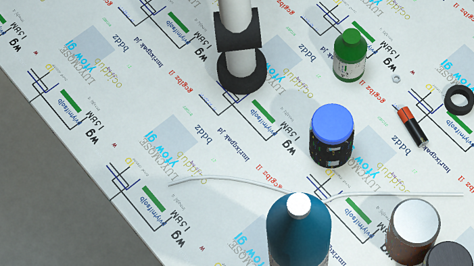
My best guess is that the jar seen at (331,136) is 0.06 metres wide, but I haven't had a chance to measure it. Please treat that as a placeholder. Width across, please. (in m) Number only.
0.07

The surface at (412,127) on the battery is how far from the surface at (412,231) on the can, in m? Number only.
0.22

